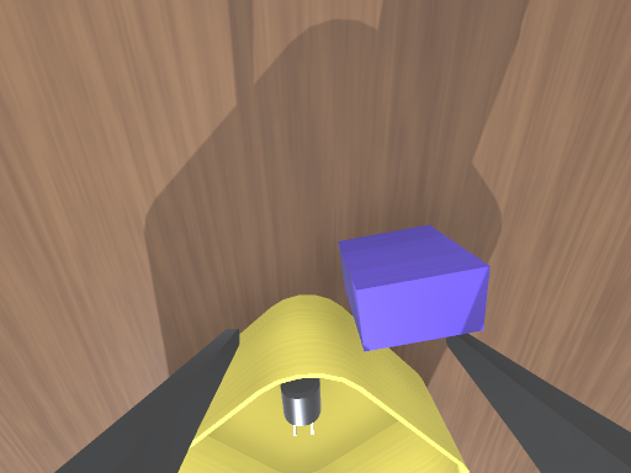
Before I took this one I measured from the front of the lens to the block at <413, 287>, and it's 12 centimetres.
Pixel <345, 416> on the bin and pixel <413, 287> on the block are 18.8 centimetres apart.
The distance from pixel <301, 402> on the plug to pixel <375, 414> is 10.1 centimetres.
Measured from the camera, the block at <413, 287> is 12 centimetres away.
